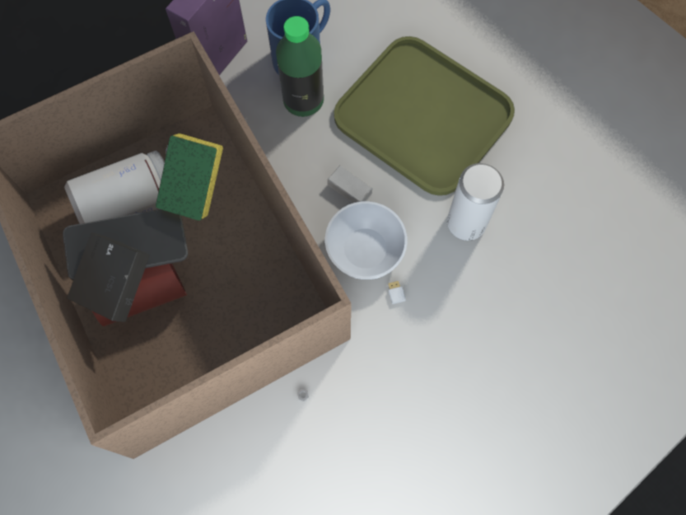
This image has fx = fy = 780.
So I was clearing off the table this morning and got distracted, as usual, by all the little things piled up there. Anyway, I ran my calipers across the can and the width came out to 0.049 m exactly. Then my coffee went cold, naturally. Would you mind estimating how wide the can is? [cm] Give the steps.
Real size ≈ 4.9 cm (given)
So the width is 4.9 cm.
